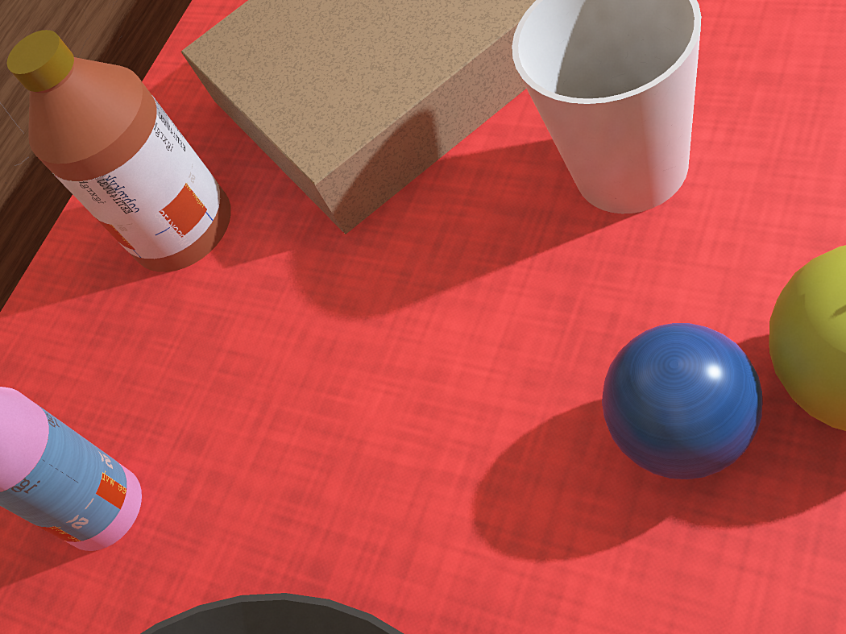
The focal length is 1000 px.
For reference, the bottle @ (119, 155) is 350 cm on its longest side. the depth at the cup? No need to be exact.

53 cm

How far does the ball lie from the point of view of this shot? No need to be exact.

41 cm

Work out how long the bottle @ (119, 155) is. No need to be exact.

350 cm can't be right. It looks like about 16 cm.

